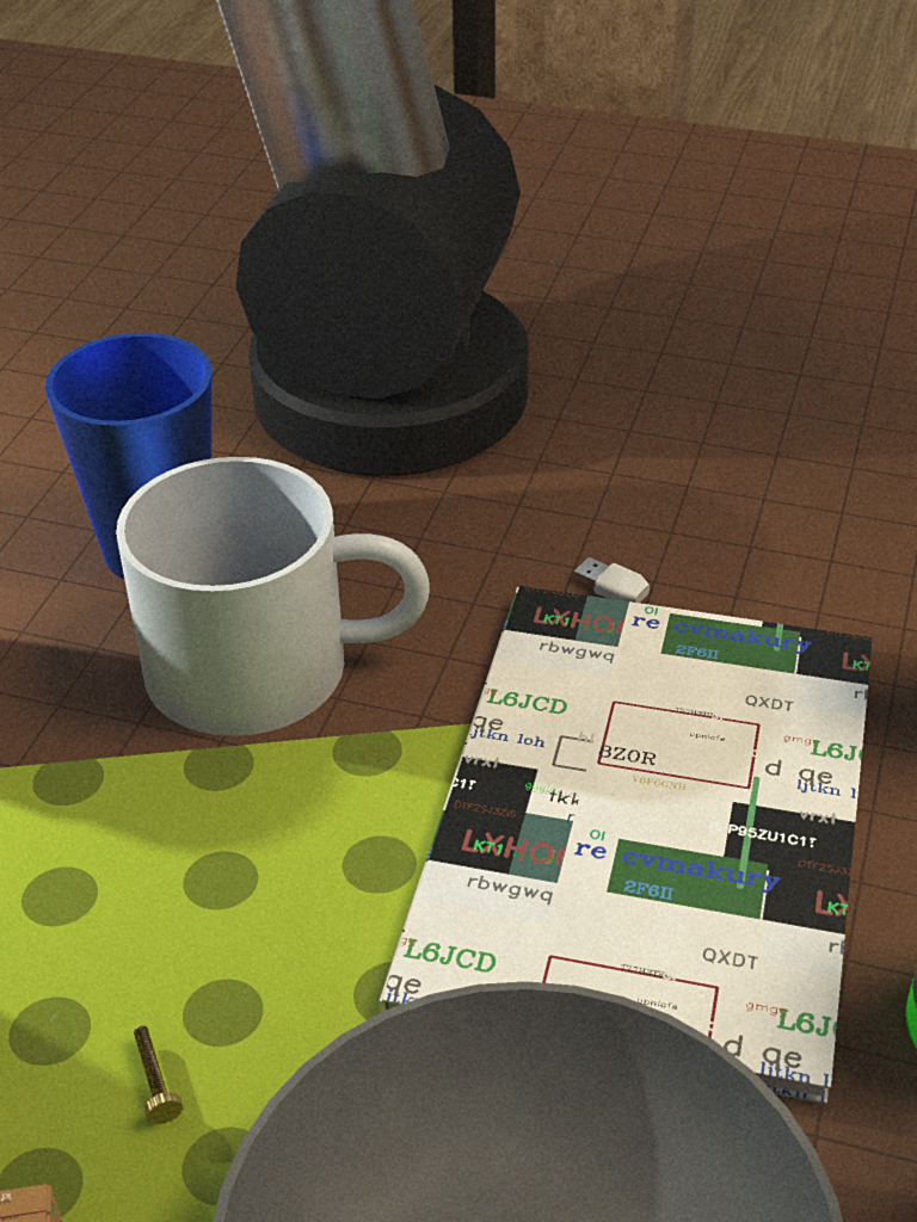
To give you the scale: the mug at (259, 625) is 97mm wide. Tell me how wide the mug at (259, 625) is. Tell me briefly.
The true width of the mug at (259, 625) is 97mm.

